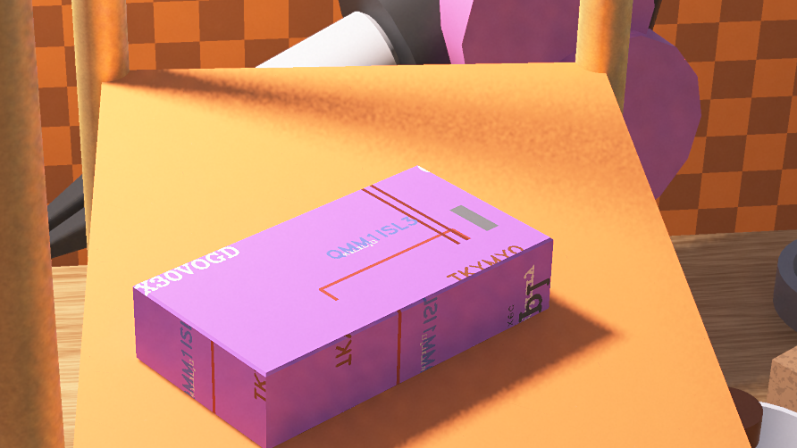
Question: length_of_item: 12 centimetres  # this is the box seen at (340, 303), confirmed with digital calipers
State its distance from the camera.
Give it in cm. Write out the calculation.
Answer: Real span = 12.0 cm (as stated)
Edge pixels: (169, 380), (530, 227)
Apparent span = sqrt((530 - 169)**2 + (380 - 227)**2) = 392 px
Focal length ~ 2070 px
Distance = focal length * real span / apparent span = 2070 * 12.0 / 392 = 63.4 cm
